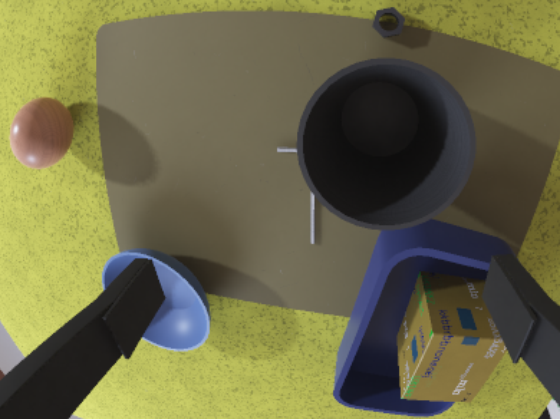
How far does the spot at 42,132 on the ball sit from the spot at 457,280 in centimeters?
approx. 38.2 cm
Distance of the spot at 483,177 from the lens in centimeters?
approx. 22.5 cm
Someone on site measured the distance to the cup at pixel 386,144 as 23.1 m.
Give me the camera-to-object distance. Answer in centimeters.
Roughly 23.1 cm. The 23.1 m figure must have the wrong number or unit.
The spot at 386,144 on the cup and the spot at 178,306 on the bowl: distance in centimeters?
approx. 27.1 cm
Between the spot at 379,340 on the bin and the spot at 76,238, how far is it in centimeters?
approx. 36.3 cm
